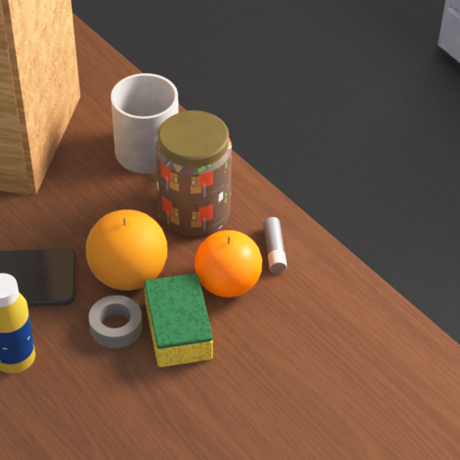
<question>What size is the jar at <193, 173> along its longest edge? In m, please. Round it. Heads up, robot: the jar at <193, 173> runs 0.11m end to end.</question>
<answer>0.11m</answer>
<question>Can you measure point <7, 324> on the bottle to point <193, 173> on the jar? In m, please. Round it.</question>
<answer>0.2m</answer>
